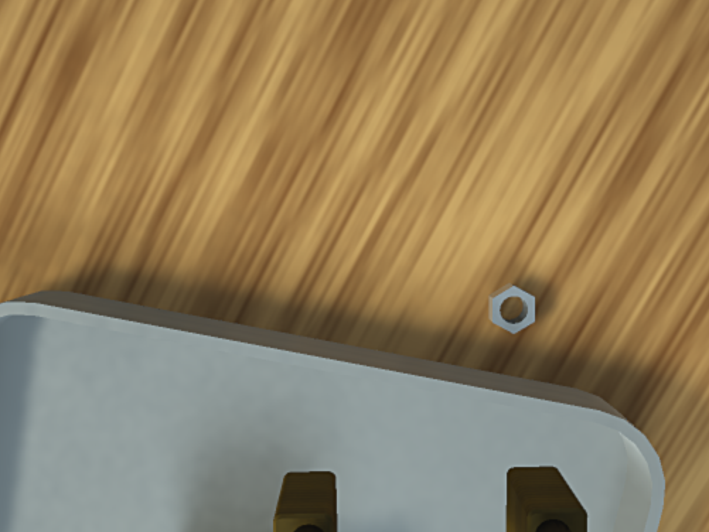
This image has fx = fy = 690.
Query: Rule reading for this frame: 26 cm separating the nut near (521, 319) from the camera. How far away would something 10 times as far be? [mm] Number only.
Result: 2600
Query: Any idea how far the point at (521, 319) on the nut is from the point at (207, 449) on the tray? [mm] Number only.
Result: 131
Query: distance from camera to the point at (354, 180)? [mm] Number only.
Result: 261
